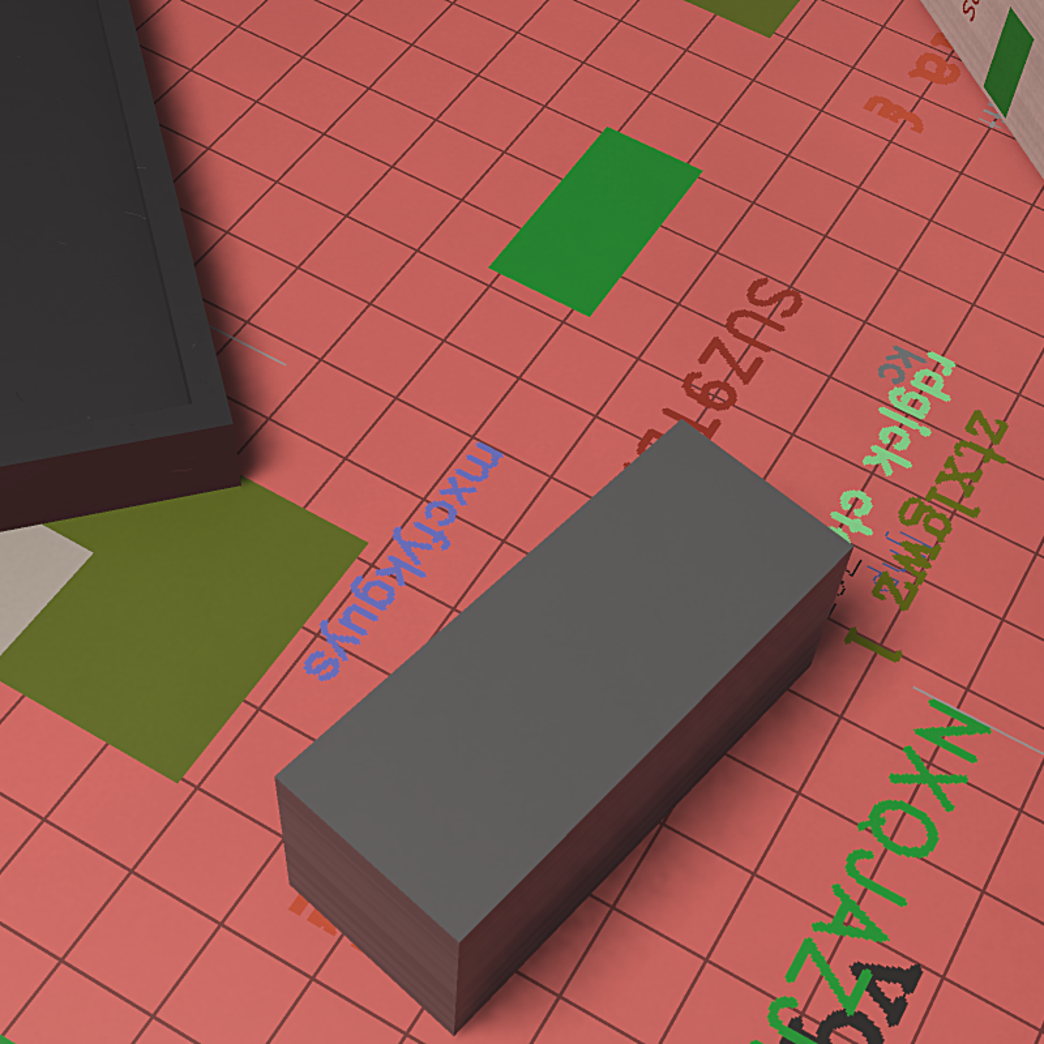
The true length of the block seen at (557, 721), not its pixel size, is 2.7 inches.
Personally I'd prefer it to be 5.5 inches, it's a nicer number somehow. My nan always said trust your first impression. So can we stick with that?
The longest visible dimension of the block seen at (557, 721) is 2.7 inches.
